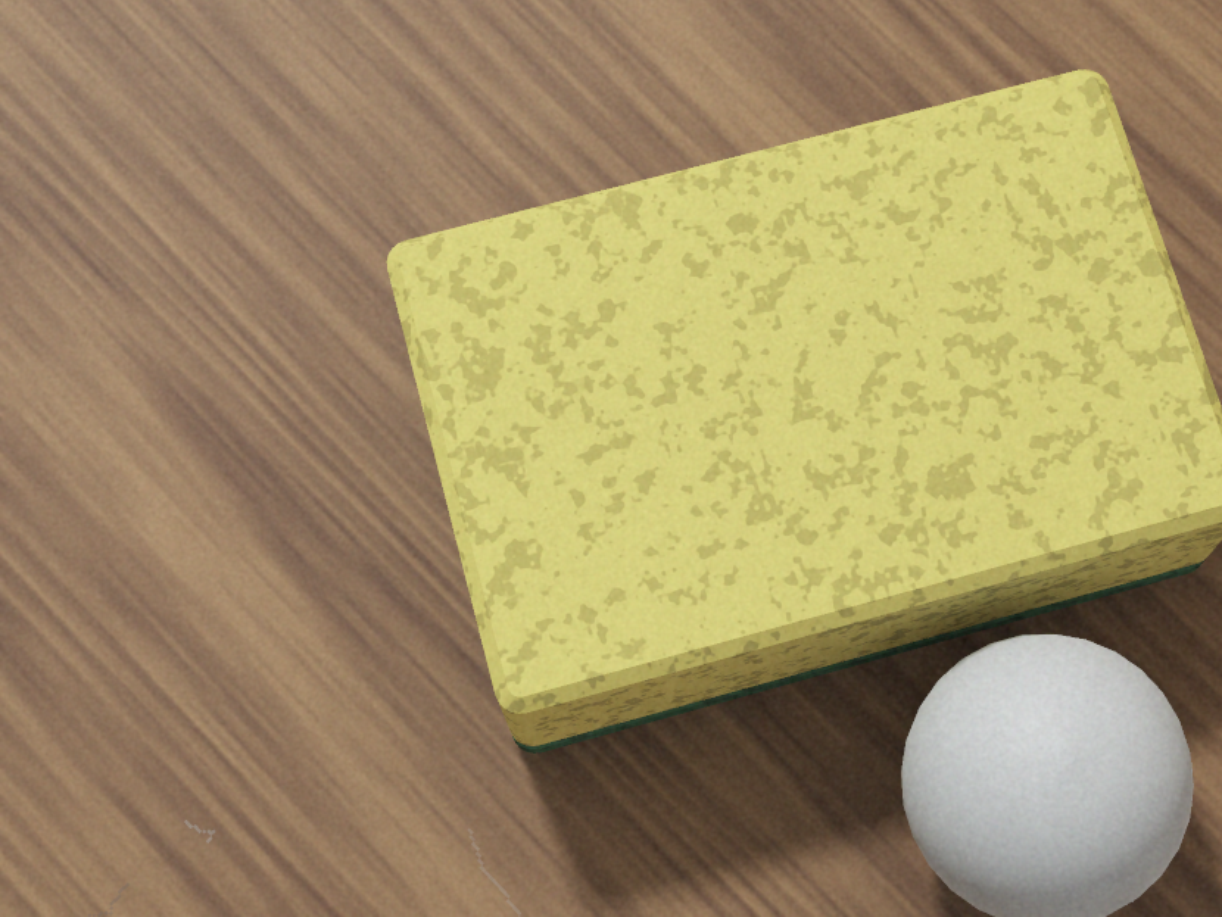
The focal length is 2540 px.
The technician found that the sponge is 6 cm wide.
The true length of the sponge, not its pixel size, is 8 cm.
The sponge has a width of 6 cm.
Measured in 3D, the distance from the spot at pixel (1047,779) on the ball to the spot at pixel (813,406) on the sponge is 5 cm.
